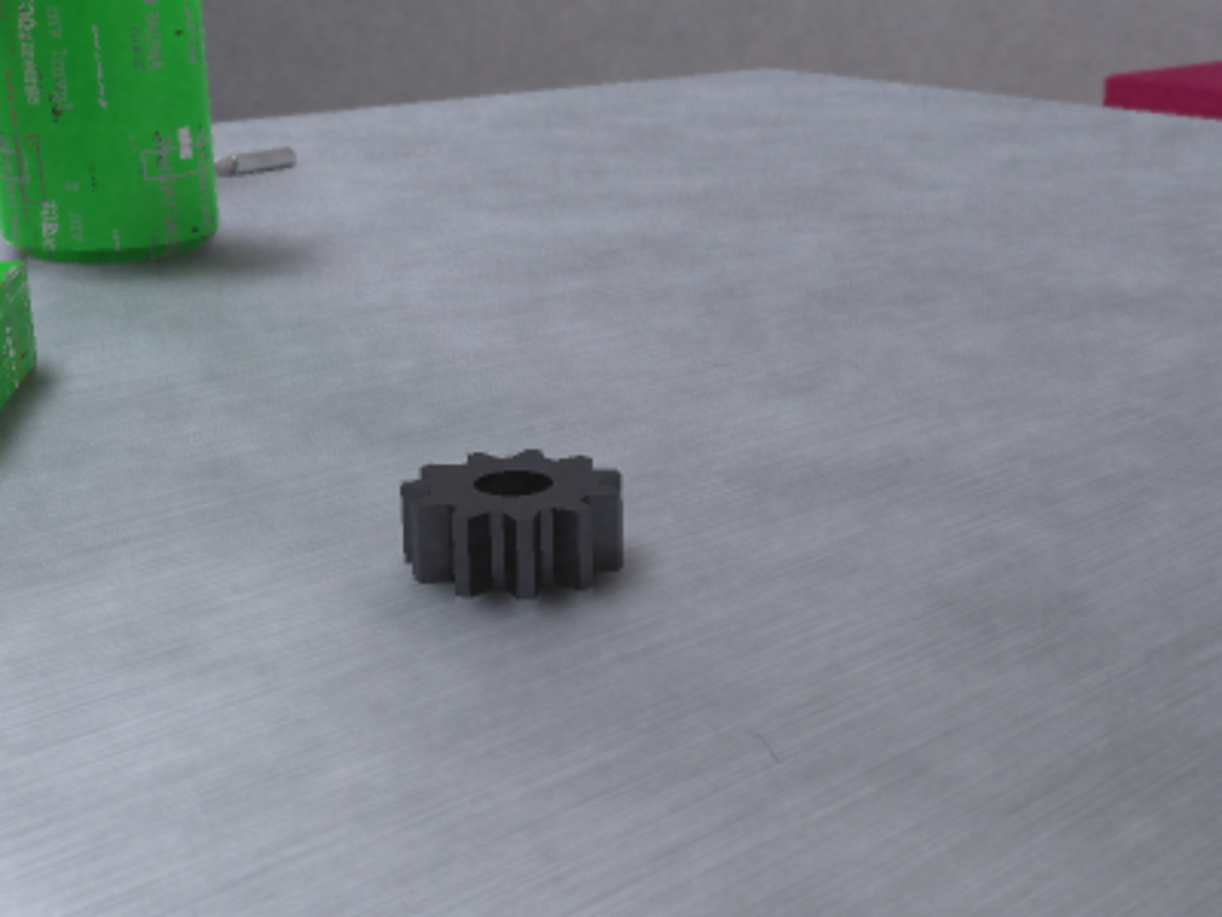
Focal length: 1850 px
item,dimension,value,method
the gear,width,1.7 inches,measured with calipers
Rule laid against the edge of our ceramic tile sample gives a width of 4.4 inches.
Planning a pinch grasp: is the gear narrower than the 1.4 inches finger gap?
Nope.
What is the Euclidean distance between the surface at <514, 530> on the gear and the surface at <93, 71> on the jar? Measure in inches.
14
